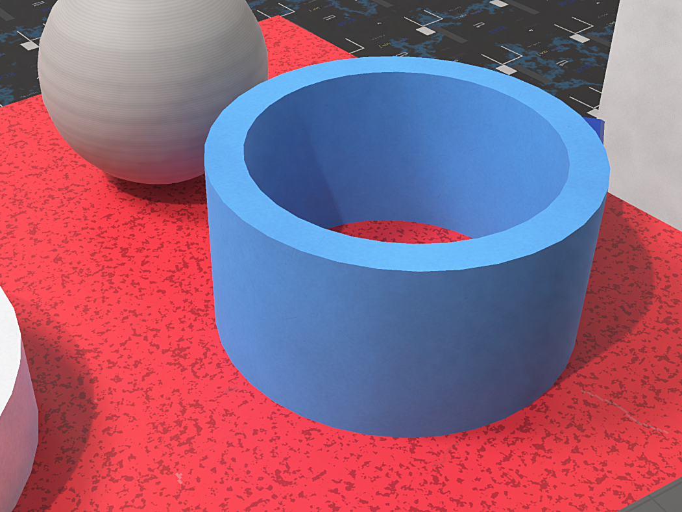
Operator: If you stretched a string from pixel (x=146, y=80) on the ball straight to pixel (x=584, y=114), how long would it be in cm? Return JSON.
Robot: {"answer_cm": 178.9}
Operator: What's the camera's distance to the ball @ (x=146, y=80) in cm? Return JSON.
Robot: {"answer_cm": 26.7}
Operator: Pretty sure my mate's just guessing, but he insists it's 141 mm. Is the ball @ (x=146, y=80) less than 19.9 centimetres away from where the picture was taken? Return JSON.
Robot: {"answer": false}
